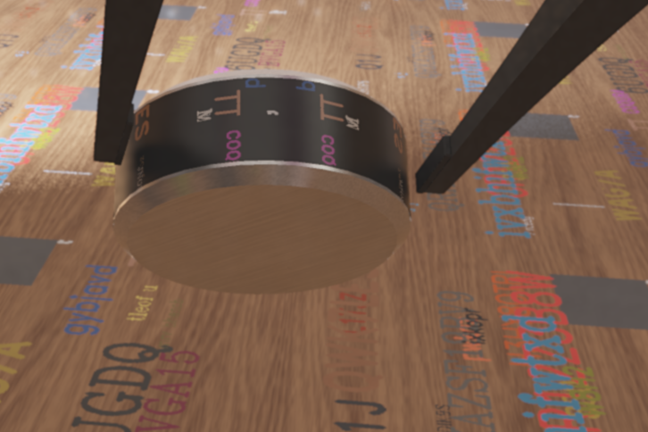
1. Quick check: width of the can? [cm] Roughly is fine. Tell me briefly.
8 cm wide.
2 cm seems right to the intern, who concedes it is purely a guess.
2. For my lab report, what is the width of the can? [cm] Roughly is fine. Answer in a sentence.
I'd say 8 cm.
